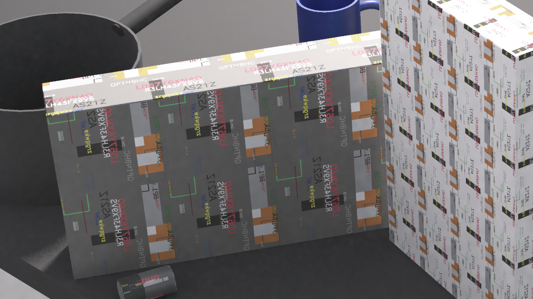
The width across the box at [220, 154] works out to 19cm.
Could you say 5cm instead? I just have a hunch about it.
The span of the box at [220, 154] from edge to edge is 19cm.
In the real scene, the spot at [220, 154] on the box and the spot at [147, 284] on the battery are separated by 14cm, point to point.
